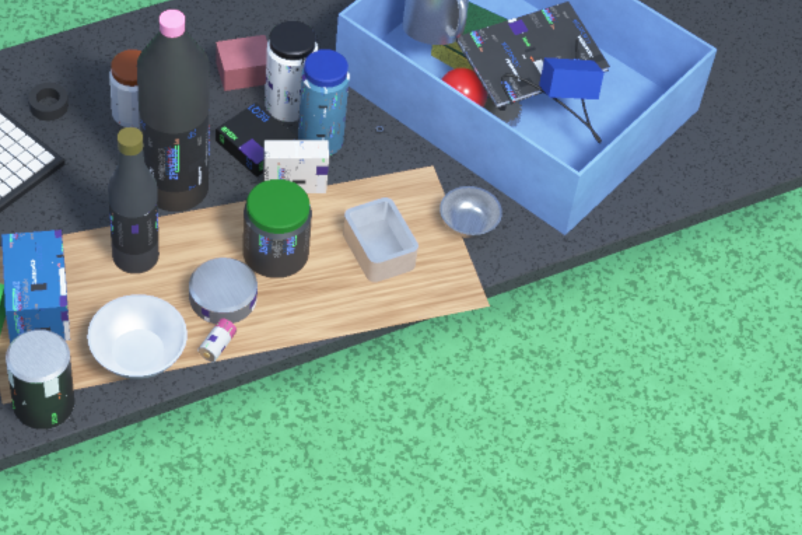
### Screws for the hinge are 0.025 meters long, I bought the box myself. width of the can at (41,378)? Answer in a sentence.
That'd be about 0.07 meters.

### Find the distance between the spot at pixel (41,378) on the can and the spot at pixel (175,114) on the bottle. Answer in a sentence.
I get 0.37 meters.

